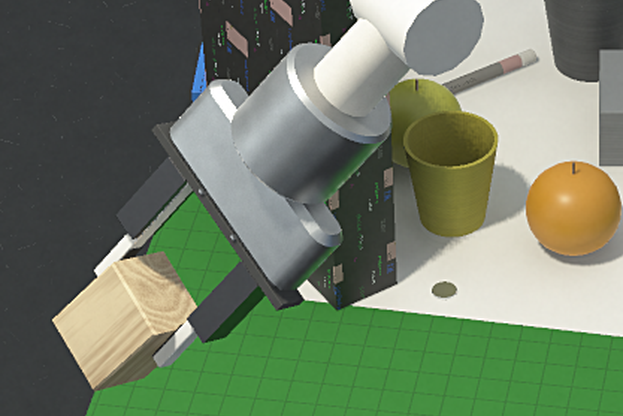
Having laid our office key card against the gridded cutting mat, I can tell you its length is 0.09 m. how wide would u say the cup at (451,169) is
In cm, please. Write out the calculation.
Depth: about 246.4 cm
Opposite edges: (408, 166), (490, 180)
Size in the image = sqrt((490 - 408)^2 + (180 - 166)^2) = 83 px
Focal length: about 3200 px
True size = depth * size in the image / focal length = 246.4 * 83 / 3200 = 6.4 cm
